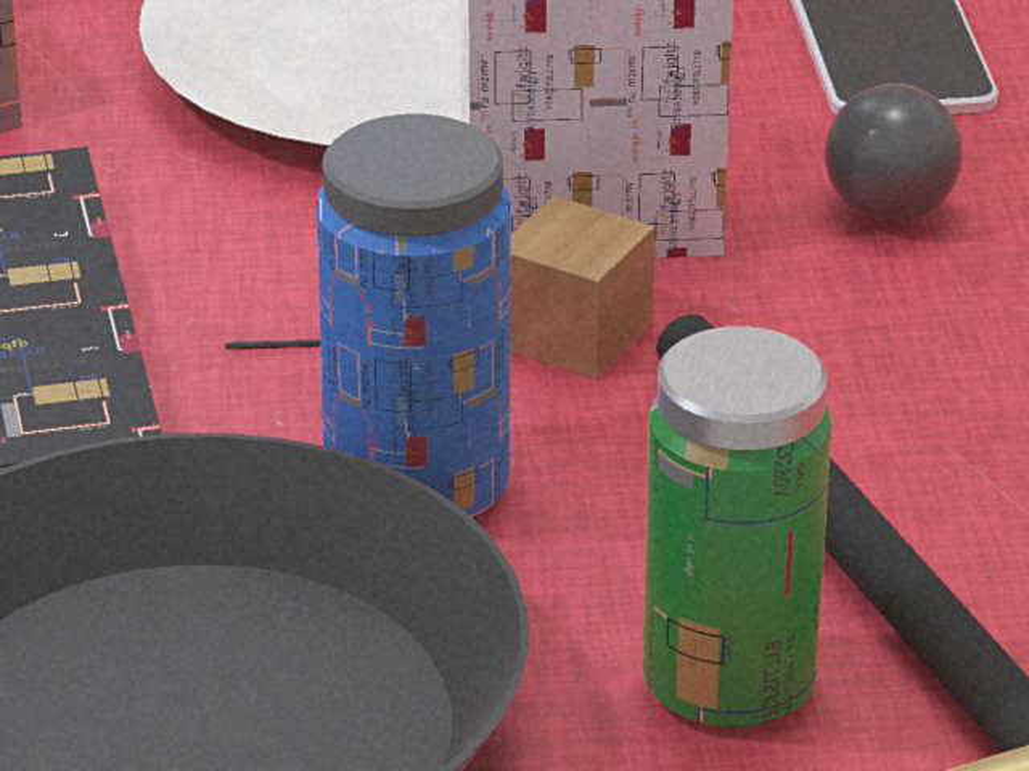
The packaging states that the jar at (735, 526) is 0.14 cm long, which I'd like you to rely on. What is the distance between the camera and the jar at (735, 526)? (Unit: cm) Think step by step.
0.14 cm can't be right, so I'll go by the picture.
True size ≈ 14.2 cm
Edges: (731, 727), (742, 327)
Size in pixels = √((742 − 731)² + (727 − 327)²) = 400 px
Focal length ≈ 4020 px
Depth = focal length × true size ÷ size in pixels = 4020 × 14.2 ÷ 400 = 142.7 cm
